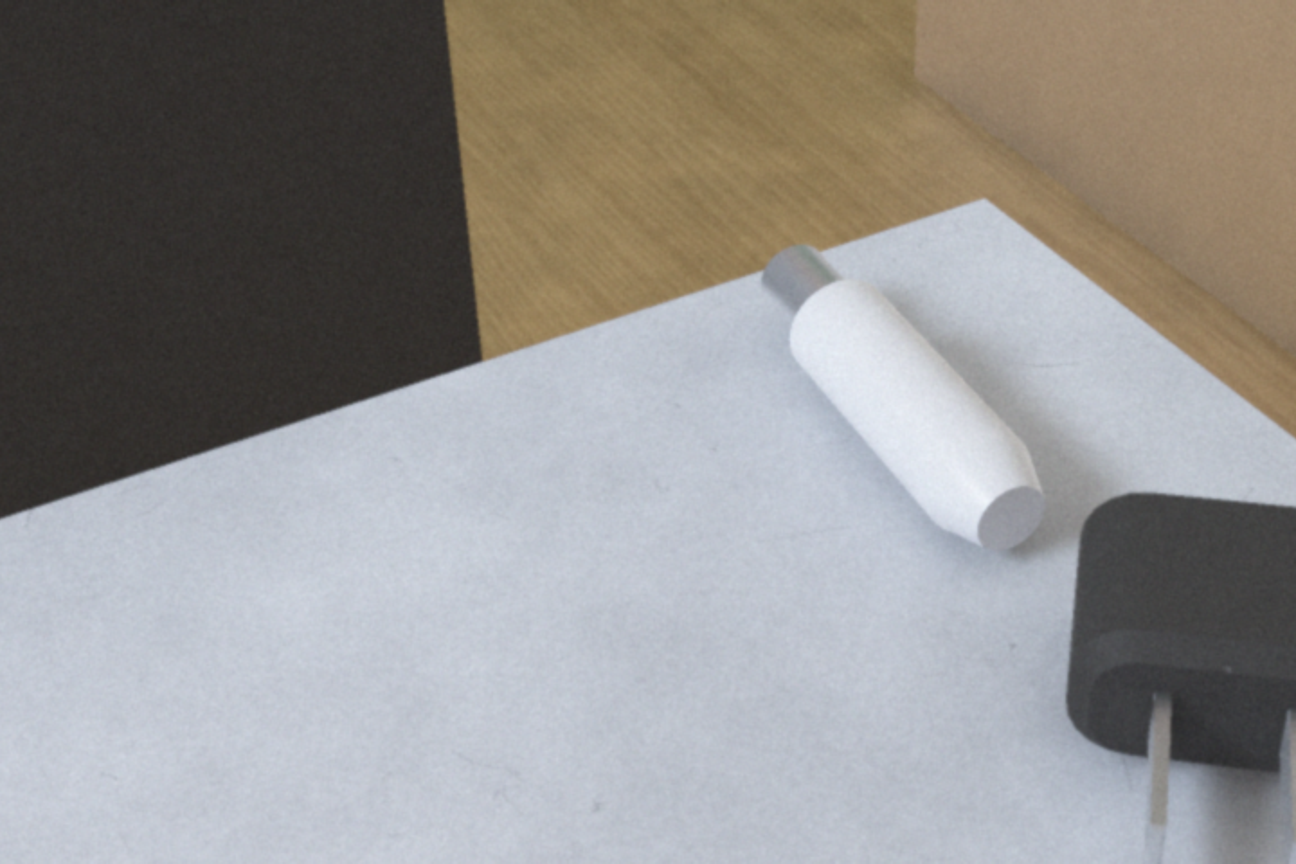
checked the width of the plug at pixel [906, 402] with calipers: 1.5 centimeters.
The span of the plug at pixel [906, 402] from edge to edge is 1.5 centimeters.
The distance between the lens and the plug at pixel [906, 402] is 28.9 centimeters.
